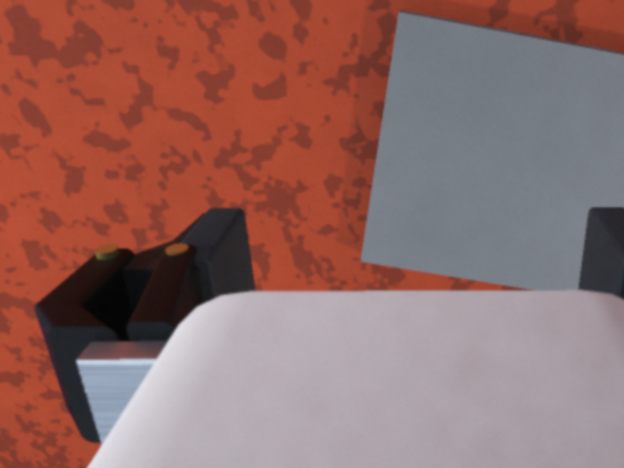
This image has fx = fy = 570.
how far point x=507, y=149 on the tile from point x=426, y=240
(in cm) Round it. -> Around 5 cm, point to point.
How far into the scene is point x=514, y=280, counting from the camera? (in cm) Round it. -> Around 23 cm.
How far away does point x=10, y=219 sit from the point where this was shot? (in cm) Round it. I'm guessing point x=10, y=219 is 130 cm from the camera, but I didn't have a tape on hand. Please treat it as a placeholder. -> That's 27 cm.
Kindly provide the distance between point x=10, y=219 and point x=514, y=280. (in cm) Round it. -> The distance is about 22 cm.
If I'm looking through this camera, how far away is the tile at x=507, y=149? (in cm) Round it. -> Approximately 20 cm.
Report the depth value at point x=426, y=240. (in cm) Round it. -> Around 23 cm.
